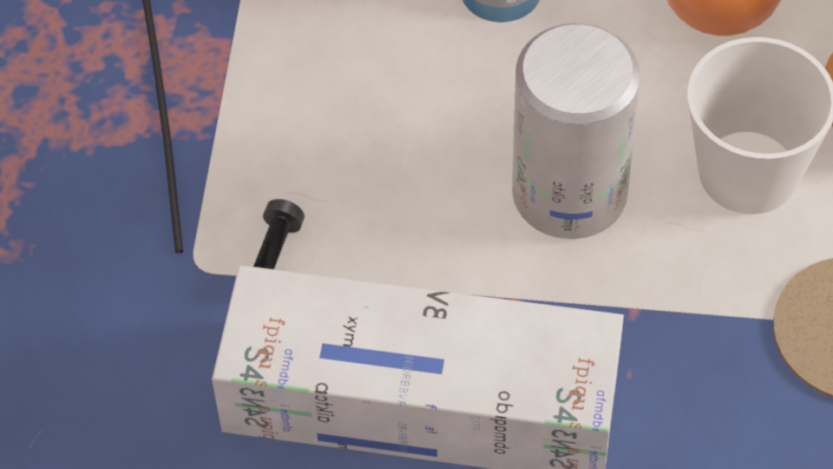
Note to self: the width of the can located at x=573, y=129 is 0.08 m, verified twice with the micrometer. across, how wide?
0.08 m
